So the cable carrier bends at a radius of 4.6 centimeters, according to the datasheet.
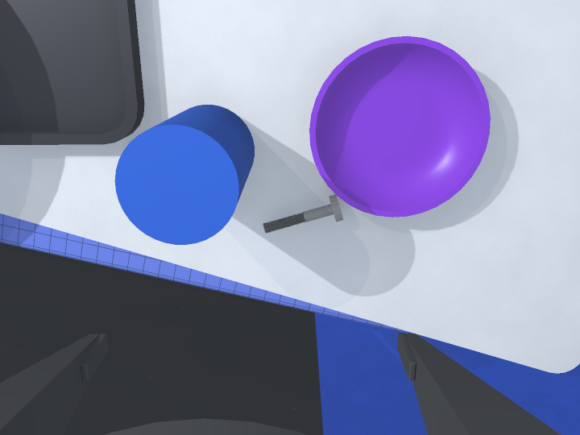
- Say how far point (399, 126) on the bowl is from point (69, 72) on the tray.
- 16.9 centimeters
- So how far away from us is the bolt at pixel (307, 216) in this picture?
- 26.8 centimeters
